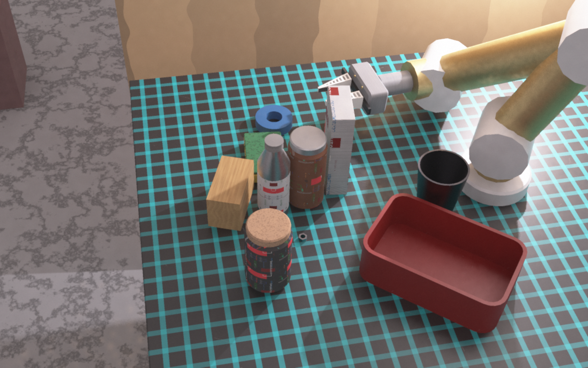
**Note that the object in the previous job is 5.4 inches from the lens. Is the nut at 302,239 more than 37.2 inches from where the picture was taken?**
yes

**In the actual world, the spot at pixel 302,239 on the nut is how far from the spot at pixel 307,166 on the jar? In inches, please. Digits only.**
4.8

